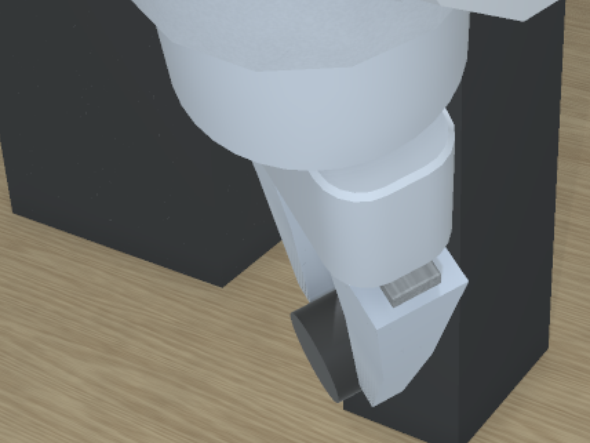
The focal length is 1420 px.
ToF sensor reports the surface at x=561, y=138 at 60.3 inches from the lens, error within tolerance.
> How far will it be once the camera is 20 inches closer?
40.3 inches
